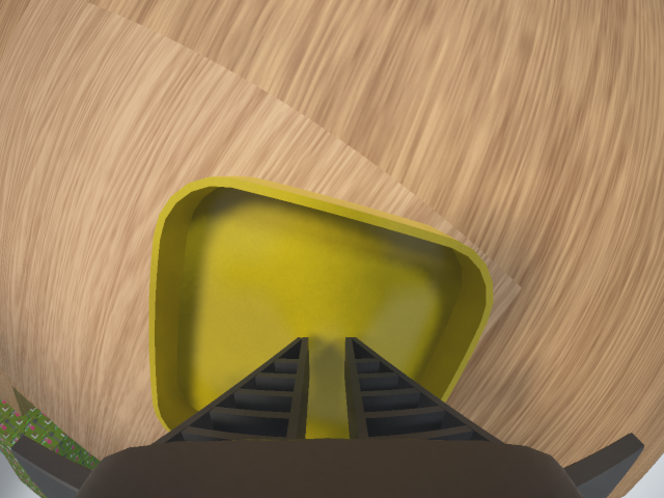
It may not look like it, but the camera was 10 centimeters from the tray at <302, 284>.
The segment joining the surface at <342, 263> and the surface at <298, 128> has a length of 5 centimeters.
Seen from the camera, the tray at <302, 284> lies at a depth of 10 centimeters.
